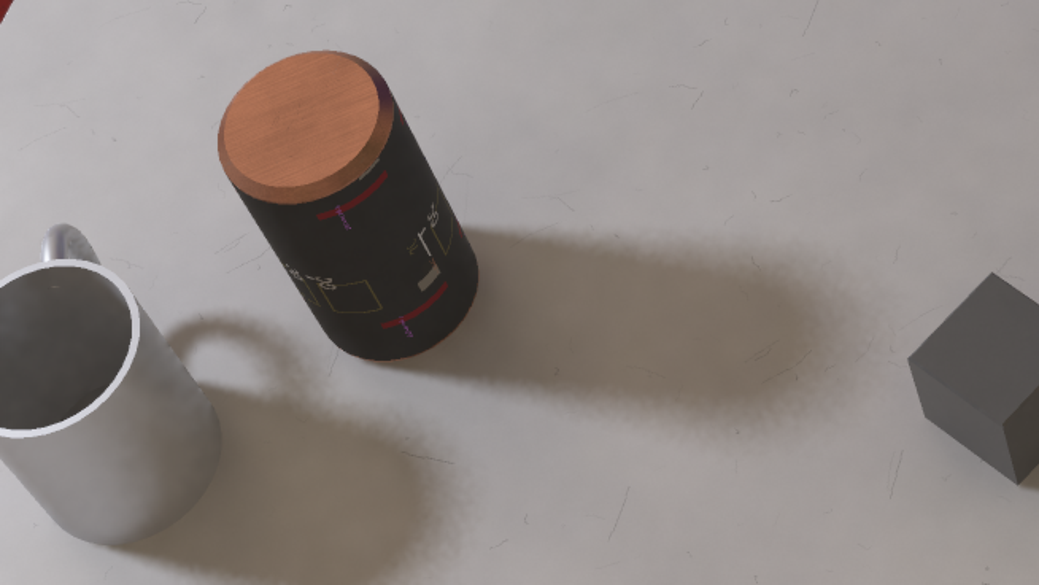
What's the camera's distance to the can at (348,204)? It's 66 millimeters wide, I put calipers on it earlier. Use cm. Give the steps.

Real size = 6.6 cm, as given
Opposite edges: (272, 247), (427, 166)
Size in pixels = √((427 - 272)² + (247 - 166)²) = 175 px
Focal length ≈ 2920 px
Distance = focal length · real size / size in pixels = 2920 · 6.6 / 175 = 110.1 cm
